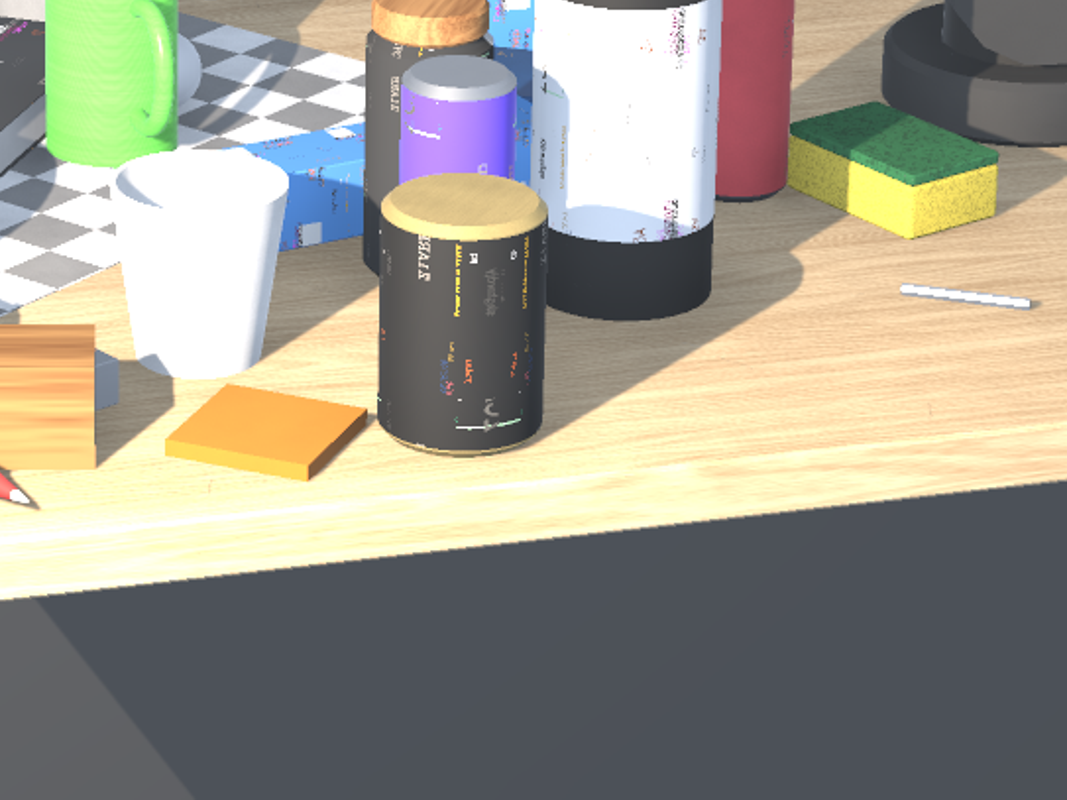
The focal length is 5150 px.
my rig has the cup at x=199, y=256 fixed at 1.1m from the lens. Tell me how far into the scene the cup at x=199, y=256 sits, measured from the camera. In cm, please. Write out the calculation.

Distance from the camera = 110.0 cm, as given
There's nothing to calculate: the depth is 110.0 cm.
